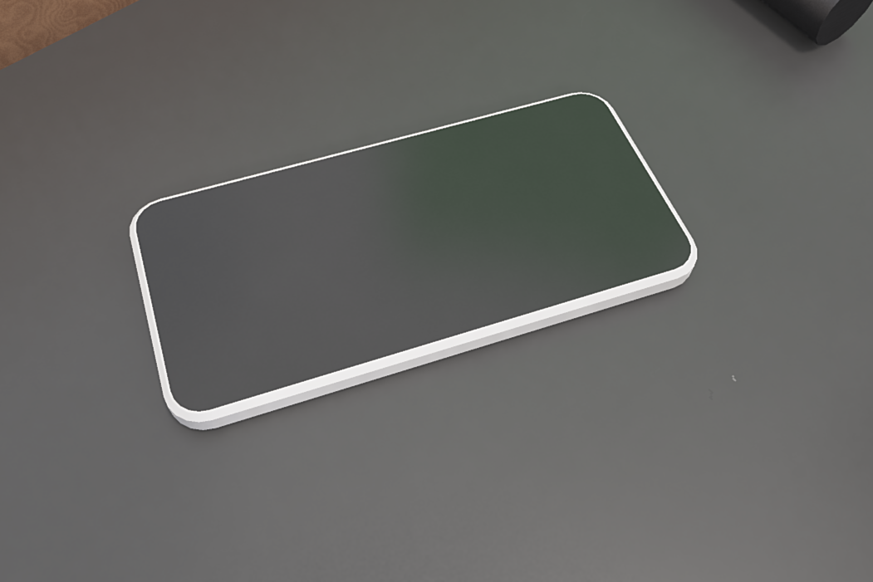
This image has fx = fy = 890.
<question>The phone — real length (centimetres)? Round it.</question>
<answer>15 cm or so.</answer>
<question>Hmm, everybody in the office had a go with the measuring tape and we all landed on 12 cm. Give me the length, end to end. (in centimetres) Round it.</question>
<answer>It's 12 cm long.</answer>
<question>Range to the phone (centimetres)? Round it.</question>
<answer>It's 20 cm away.</answer>
